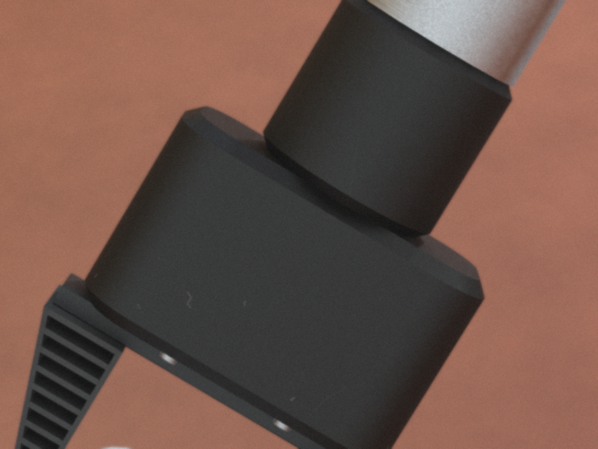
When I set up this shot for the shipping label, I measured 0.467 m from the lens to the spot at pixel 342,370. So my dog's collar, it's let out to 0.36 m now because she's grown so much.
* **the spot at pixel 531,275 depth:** 0.902 m
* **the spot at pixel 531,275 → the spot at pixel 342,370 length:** 0.442 m
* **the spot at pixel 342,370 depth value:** 0.467 m
